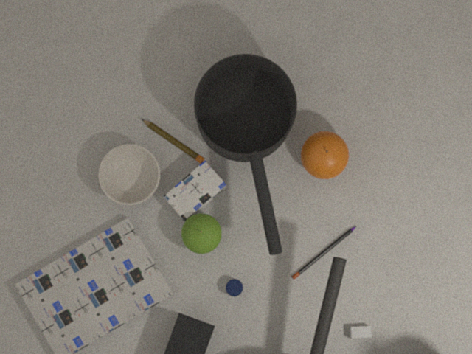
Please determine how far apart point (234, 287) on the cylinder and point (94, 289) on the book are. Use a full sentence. The Euclidean distance from point (234, 287) on the cylinder to point (94, 289) on the book measures 24 cm.
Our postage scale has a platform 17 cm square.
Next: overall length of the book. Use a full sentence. Along its longest axis, the book measures 22 cm.
